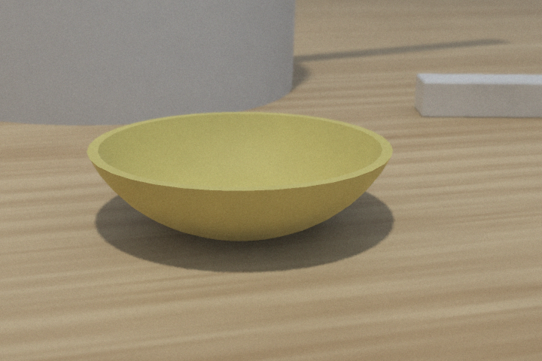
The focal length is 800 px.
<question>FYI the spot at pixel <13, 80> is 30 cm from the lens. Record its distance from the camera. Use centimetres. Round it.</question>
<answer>30</answer>
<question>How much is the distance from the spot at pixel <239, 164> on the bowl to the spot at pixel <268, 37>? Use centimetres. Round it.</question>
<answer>12</answer>
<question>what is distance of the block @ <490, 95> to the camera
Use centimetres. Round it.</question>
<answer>32</answer>
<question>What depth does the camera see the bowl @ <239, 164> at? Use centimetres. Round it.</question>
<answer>23</answer>
